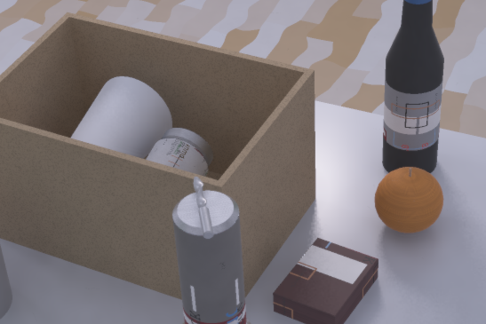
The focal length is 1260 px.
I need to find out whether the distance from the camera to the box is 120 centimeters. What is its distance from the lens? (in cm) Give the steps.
Real span ≈ 7.4 cm
Edge pixels: (297, 263), (355, 307)
Apparent span = √((355 - 297)² + (307 - 263)²) = 73 px
Depth = focal length · real span / apparent span = 1260 · 7.4 / 73 = 127.7 cm
